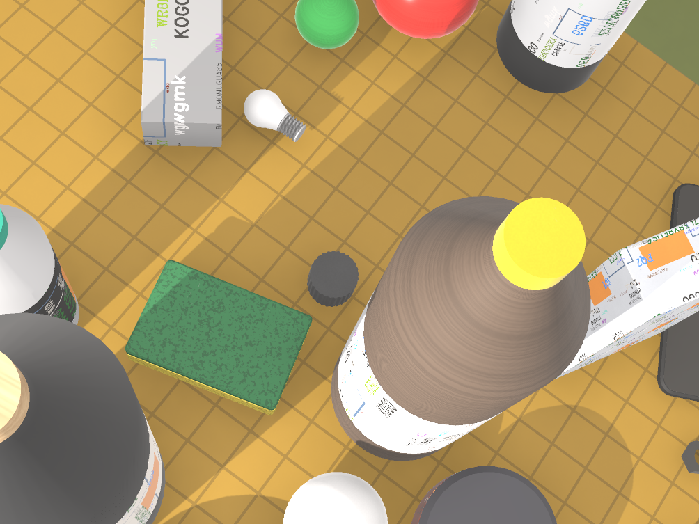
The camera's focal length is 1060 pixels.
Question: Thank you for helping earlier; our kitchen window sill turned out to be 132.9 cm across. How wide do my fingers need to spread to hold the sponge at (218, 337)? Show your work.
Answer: Depth ≈ 62.4 cm
Opposite edges: (197, 386), (238, 286)
Apparent size = sqrt((238 - 197)^2 + (386 - 286)^2) = 108 px
True size = depth * apparent size / focal length = 62.4 * 108 / 1060 = 6.4 cm
